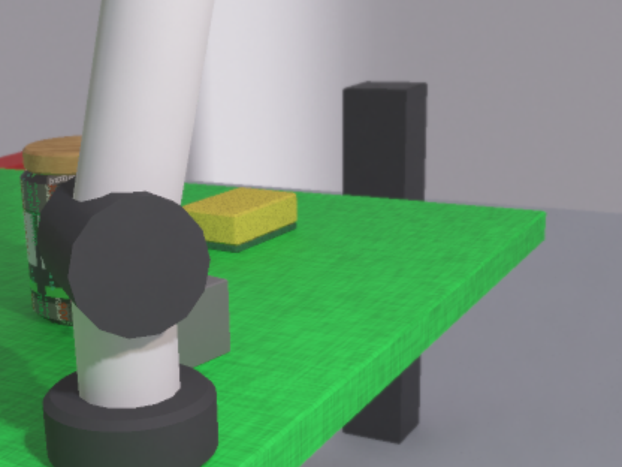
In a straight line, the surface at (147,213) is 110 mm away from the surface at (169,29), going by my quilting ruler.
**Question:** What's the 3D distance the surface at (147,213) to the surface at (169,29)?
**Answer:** 110 mm

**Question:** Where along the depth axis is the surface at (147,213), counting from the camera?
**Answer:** The depth is 647 mm.

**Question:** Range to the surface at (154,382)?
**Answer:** 690 mm from the camera.

